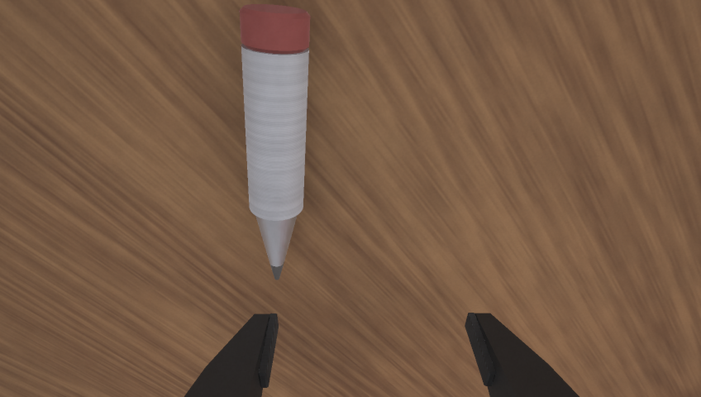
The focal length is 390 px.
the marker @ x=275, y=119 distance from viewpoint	4.2 inches
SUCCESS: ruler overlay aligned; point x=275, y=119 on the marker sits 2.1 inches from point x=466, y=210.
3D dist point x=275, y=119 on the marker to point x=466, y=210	2.1 inches
